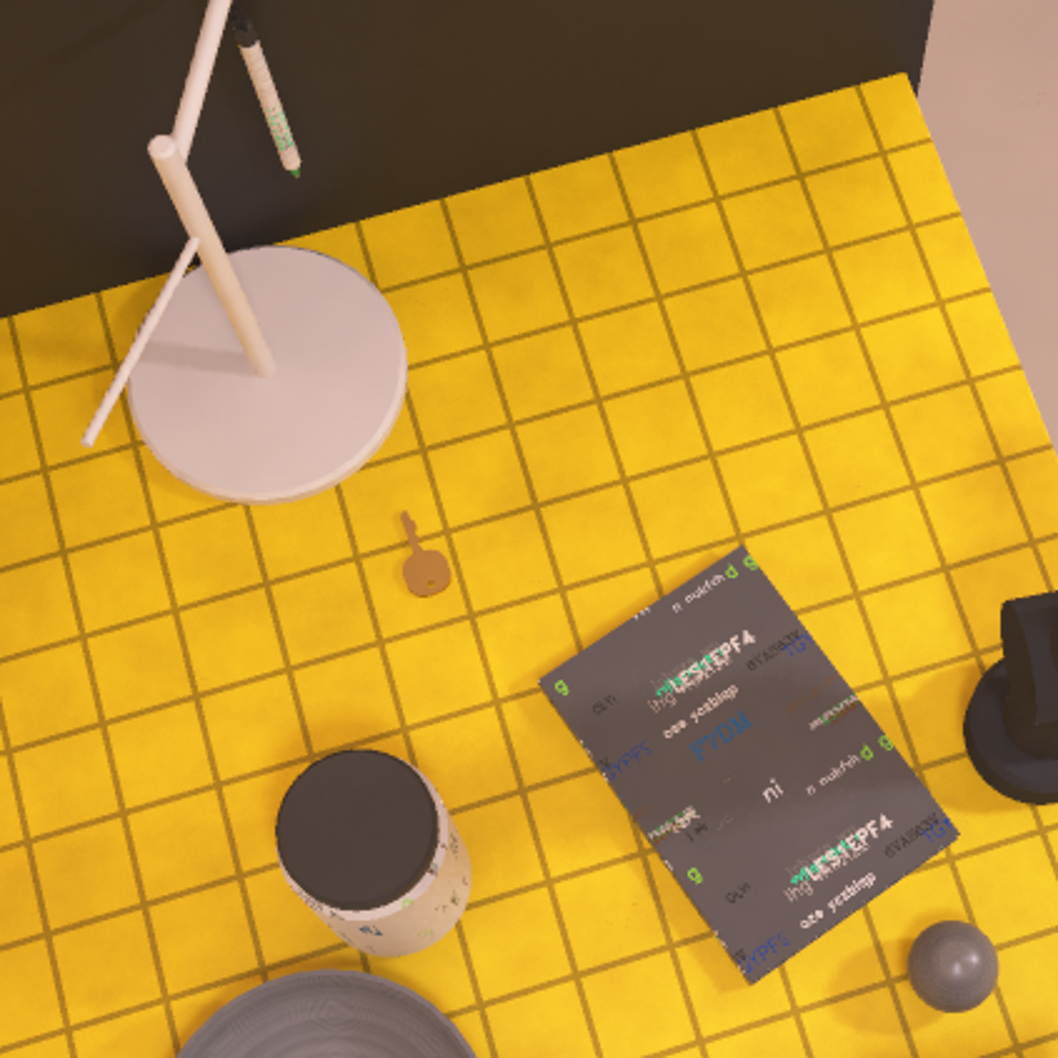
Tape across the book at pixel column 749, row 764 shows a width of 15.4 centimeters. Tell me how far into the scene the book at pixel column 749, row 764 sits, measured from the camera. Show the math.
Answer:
Actual size ≈ 15.4 cm (as stated)
Opposite edges: (644, 833), (849, 689)
Size in the image = √((849 - 644)² + (833 - 689)²) = 251 px
Focal length ≈ 2100 px
Depth = focal length · actual size / size in the image = 2100 · 15.4 / 251 = 128.8 cm
